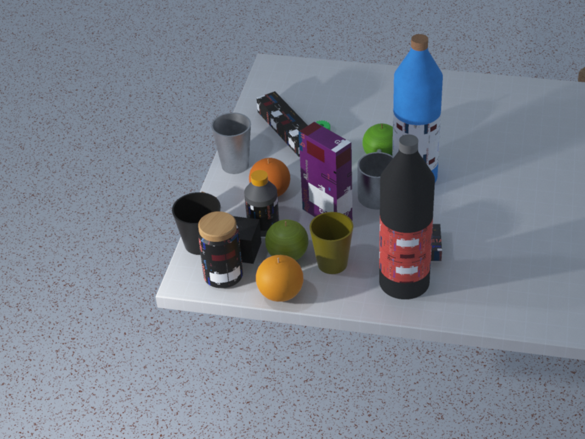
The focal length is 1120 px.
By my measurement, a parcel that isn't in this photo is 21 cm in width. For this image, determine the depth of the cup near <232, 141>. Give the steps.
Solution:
Real span: about 6.3 cm
Edge pixels: (215, 143), (249, 143)
Span in the image = 249 - 215 = 34 px
Distance from the camera = focal length * real span / span in the image = 1120 * 6.3 / 34 = 207.5 cm
